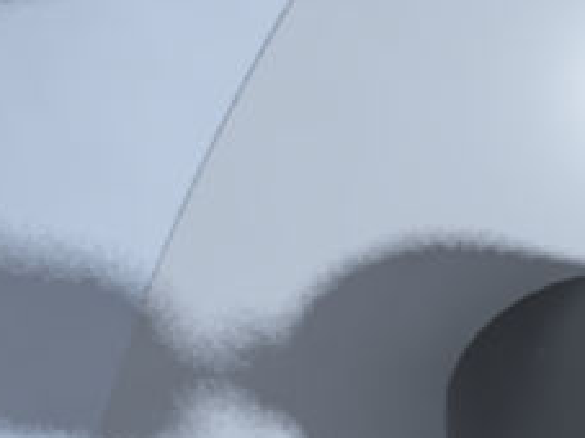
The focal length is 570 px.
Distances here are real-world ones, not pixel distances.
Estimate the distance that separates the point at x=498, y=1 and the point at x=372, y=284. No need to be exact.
About 0.07 m
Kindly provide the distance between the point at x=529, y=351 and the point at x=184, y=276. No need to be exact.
About 0.09 m
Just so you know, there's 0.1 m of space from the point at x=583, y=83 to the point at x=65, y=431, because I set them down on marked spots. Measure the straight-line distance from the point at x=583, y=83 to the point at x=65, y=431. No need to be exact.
0.1 m
